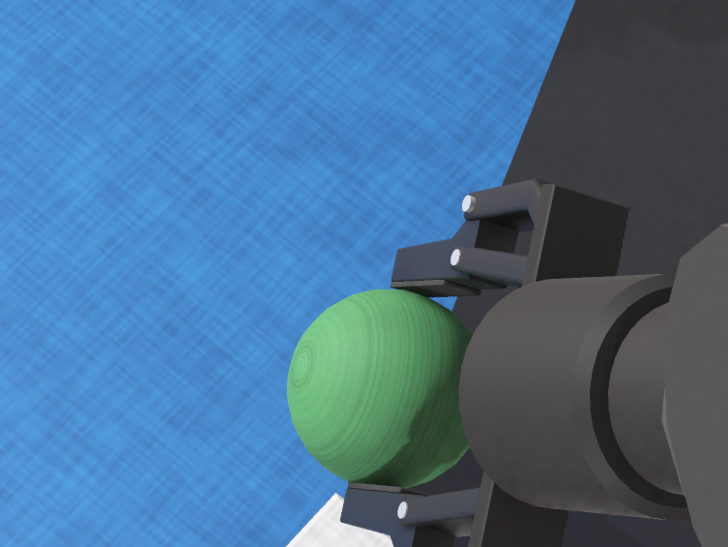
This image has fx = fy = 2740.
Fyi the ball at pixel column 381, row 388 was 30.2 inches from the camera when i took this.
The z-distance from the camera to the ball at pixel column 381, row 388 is 30.2 inches.
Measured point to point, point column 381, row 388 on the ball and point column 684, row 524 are 10.5 inches apart.
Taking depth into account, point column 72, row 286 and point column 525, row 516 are 43.7 inches apart.
